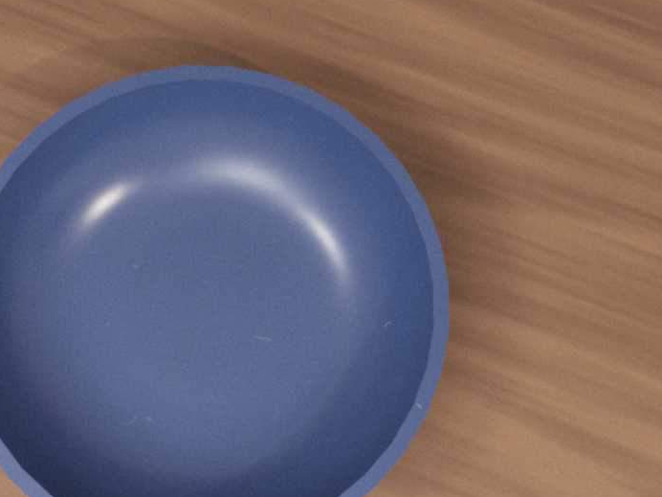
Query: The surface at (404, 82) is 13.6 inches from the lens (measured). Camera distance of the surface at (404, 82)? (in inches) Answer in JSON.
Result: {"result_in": 13.6}
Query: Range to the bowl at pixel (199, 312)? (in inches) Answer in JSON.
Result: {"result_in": 12.8}
